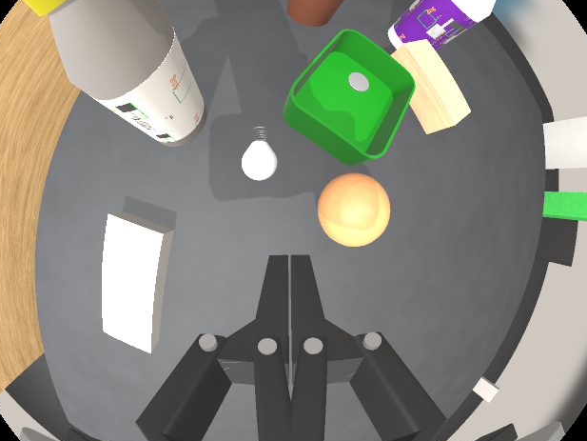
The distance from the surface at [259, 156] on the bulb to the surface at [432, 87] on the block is 18 cm.
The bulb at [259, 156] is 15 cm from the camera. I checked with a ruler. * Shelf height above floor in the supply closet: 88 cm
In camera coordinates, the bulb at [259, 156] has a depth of 15 cm.
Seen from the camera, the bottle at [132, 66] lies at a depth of 5 cm.
